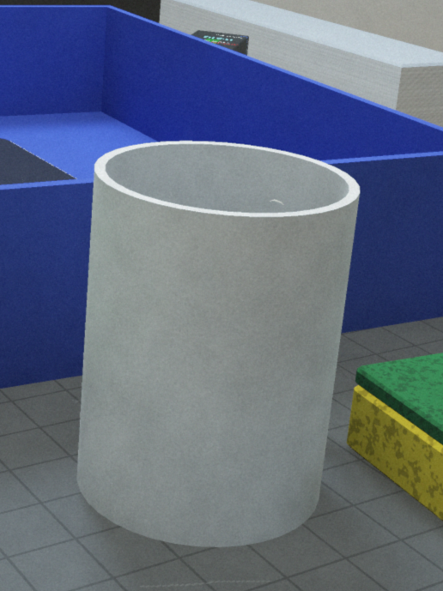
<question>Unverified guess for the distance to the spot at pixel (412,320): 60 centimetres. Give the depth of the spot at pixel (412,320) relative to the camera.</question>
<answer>around 54 centimetres</answer>
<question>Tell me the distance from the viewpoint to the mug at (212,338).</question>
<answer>around 33.6 centimetres</answer>
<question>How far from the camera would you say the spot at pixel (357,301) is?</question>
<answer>around 51.9 centimetres</answer>
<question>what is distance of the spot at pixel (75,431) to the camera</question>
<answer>around 41.7 centimetres</answer>
